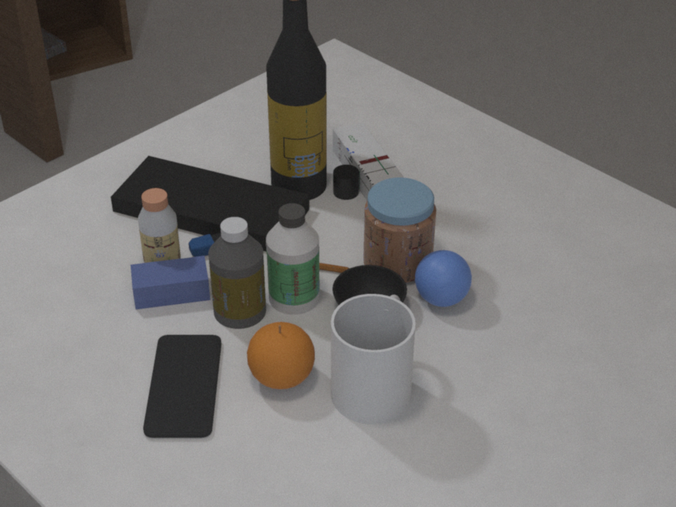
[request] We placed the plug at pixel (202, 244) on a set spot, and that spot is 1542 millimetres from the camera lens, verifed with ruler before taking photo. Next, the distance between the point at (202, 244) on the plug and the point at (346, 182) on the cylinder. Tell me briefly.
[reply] 235 millimetres
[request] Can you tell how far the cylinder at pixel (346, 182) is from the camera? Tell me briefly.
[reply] 1631 millimetres.
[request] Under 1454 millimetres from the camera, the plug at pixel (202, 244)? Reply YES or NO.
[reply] NO
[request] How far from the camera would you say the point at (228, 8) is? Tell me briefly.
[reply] The camera is 3688 millimetres from the point at (228, 8).
